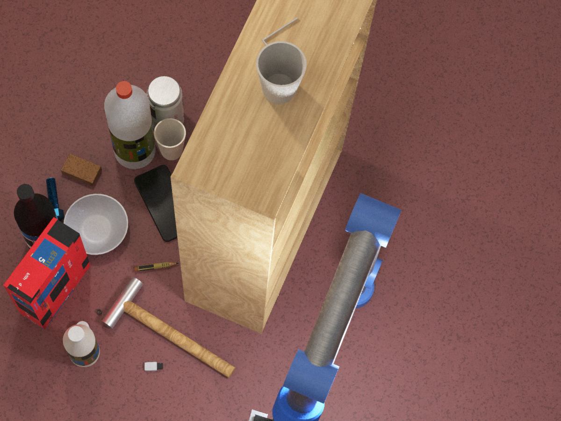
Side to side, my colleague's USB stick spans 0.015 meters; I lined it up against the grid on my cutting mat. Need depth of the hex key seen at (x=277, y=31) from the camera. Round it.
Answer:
2 meters
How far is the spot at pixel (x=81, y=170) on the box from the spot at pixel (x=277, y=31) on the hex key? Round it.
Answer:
0.8 meters
